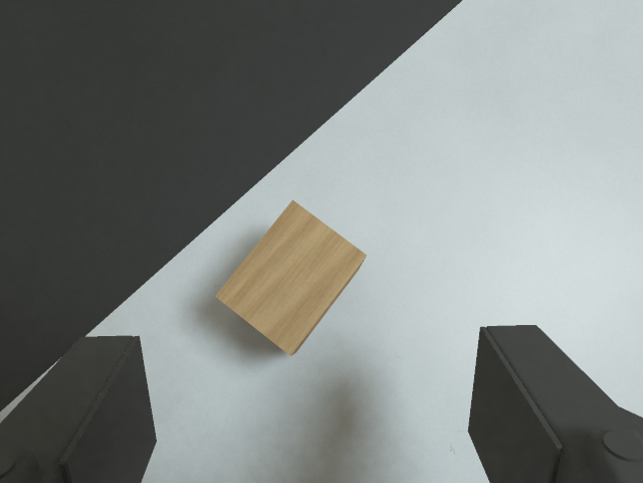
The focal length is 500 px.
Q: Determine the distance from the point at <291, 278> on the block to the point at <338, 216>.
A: 0.038 m
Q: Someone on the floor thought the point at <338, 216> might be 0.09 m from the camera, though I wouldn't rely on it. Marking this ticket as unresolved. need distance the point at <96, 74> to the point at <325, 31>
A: 0.075 m
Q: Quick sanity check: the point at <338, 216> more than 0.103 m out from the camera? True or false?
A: true
